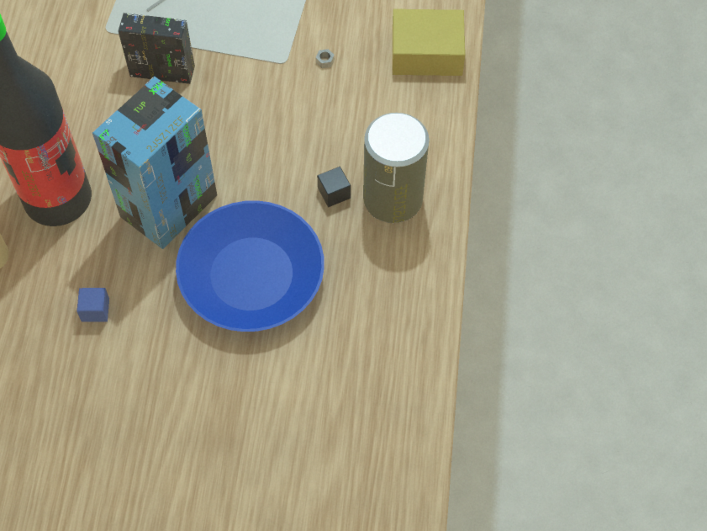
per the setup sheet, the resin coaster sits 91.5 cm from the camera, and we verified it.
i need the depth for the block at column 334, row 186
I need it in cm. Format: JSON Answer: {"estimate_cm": 130.7}
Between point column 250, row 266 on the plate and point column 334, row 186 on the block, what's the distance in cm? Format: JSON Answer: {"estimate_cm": 12.6}
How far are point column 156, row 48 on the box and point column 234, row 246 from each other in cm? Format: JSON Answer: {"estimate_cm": 24.8}
